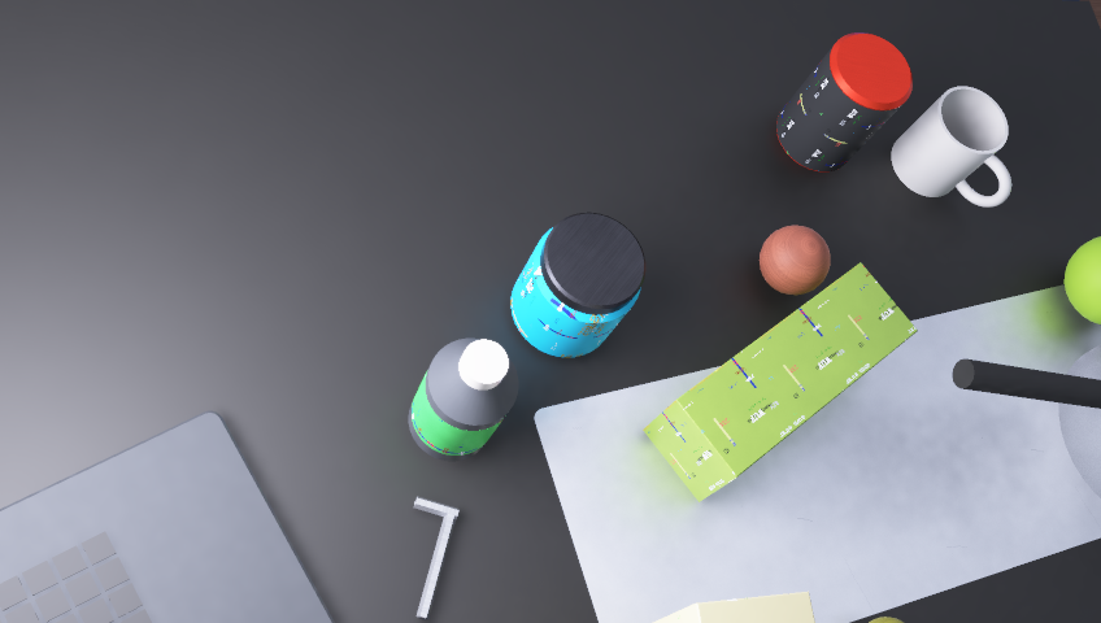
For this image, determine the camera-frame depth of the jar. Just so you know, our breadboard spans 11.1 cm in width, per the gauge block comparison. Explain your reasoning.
Real size ≈ 7.9 cm
Opposite edges: (532, 254), (624, 315)
Apparent size = √((624 − 532)² + (315 − 254)²) = 110 px
Focal length ≈ 1190 px
Distance from the camera = focal length × real size / apparent size = 1190 × 7.9 / 110 = 85.5 cm
